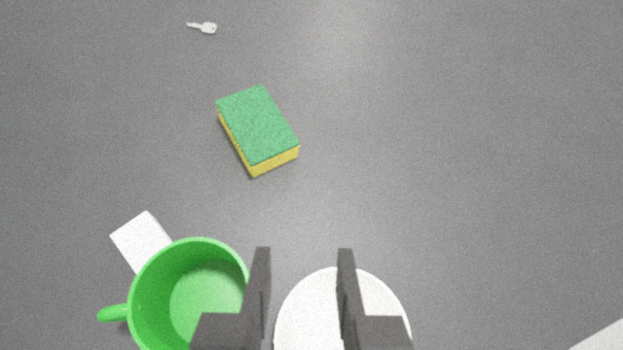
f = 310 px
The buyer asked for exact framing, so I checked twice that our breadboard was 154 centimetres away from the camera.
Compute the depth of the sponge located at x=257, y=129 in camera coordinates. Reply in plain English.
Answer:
Measured from the camera, the sponge located at x=257, y=129 is 37.8 centimetres away.
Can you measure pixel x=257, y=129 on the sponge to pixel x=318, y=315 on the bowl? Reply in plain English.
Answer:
A straight line from pixel x=257, y=129 on the sponge to pixel x=318, y=315 on the bowl would be 22.3 centimetres long.
